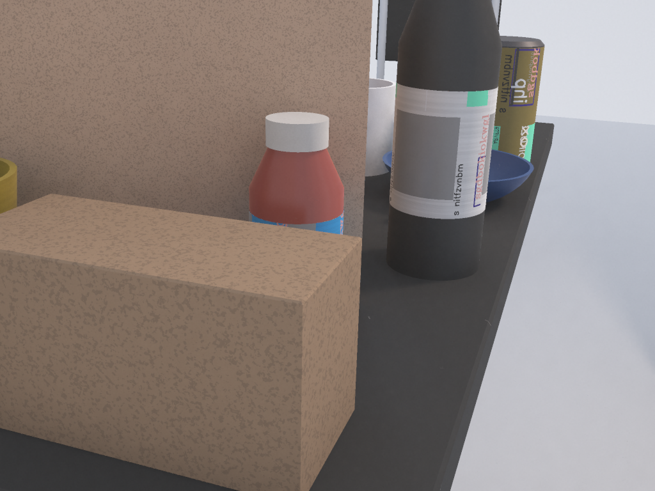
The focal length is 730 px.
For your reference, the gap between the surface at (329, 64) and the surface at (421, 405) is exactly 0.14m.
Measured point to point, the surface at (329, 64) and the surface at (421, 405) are 0.14m apart.
